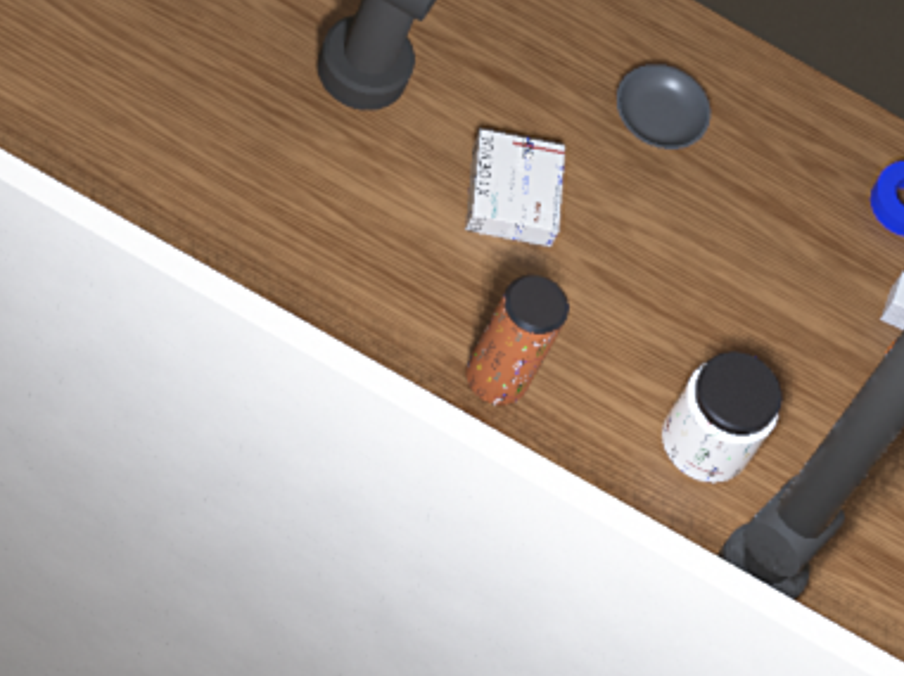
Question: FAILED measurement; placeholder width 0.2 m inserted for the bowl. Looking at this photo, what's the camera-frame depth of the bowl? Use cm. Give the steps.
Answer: Physical size: about 7.9 cm
Edges: (618, 106), (708, 106)
Size in pixels = 708 - 618 = 90 px
Focal length: about 3800 px
Distance from the camera = focal length * physical size / size in pixels = 3800 * 7.9 / 90 = 333.6 cm
